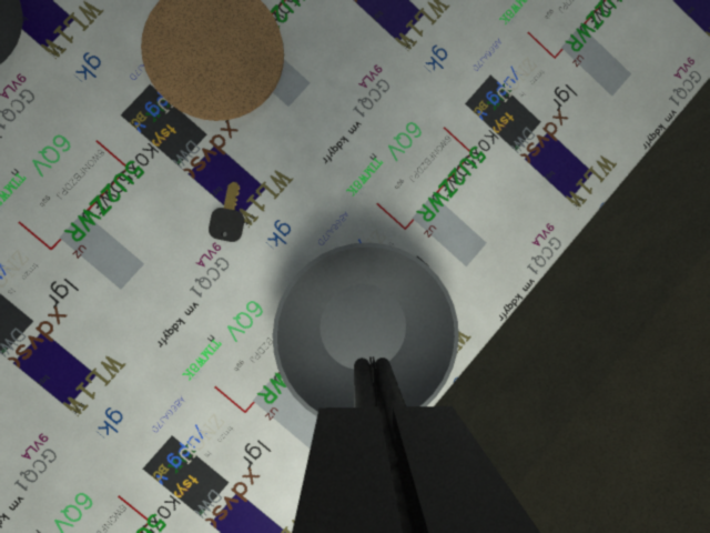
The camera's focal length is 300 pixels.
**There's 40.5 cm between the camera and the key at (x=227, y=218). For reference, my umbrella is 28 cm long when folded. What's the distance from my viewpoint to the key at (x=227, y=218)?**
40.5 cm

